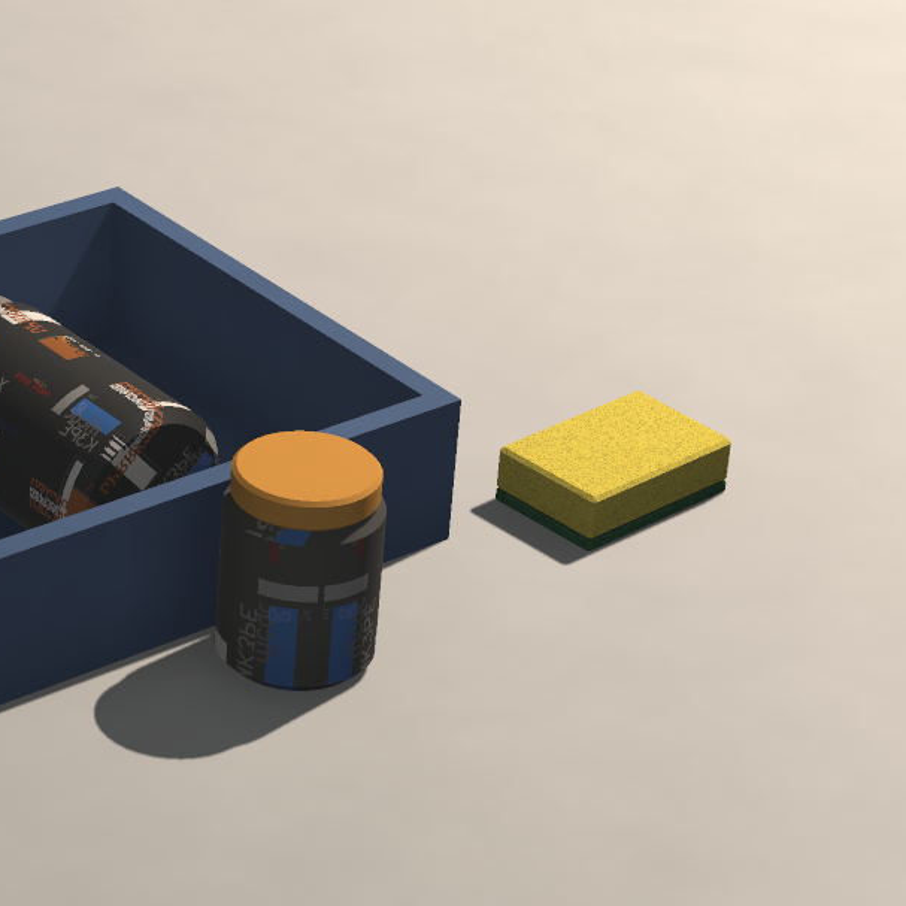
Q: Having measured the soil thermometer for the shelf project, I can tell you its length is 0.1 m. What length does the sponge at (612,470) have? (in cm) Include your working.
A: Depth ≈ 209.5 cm
Opposite edges: (516, 511), (710, 429)
Span in the image = √((710 − 516)² + (511 − 429)²) = 211 px
Focal length ≈ 4360 px
Physical span = depth × span in the image ÷ focal length = 209.5 × 211 ÷ 4360 = 10.1 cm
